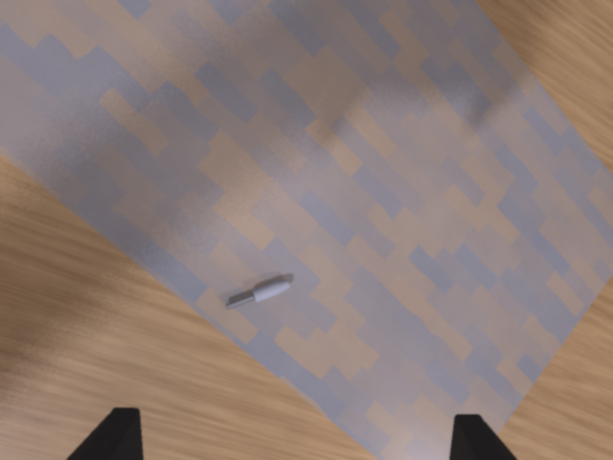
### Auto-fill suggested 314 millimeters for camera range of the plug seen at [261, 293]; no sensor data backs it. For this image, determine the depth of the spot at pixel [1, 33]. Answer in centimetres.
21.9cm

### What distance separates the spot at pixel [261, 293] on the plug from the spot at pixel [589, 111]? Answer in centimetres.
28.9cm

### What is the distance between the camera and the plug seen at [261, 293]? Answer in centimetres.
25.3cm

